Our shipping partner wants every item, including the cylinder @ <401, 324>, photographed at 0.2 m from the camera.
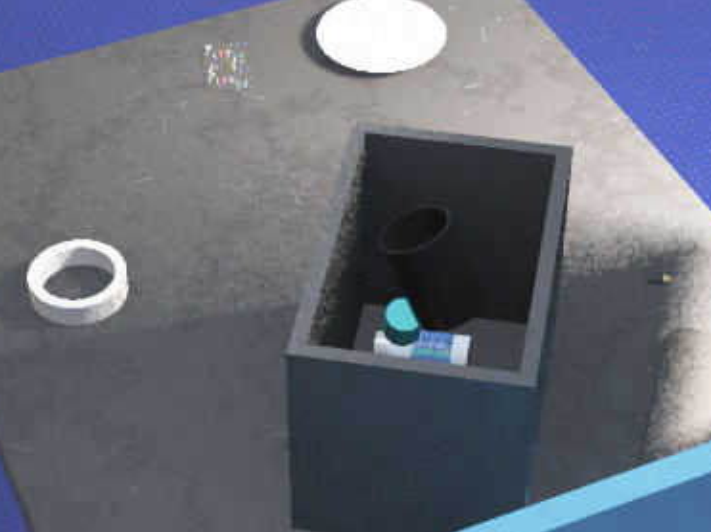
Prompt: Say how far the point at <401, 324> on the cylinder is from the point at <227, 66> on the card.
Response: 0.53 m

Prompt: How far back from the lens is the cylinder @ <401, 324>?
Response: 1.79 m

